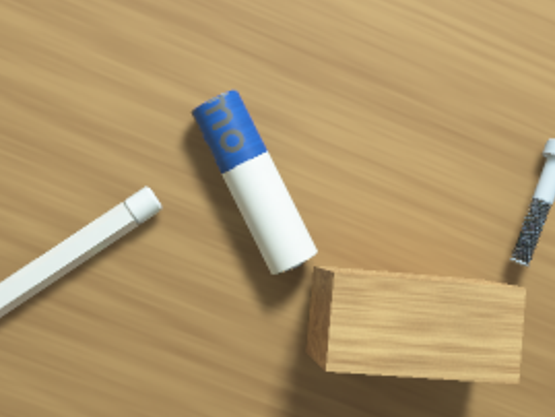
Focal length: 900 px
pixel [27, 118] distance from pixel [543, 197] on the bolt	190 millimetres
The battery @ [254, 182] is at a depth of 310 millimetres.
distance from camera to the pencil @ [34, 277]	310 millimetres
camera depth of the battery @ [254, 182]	310 millimetres
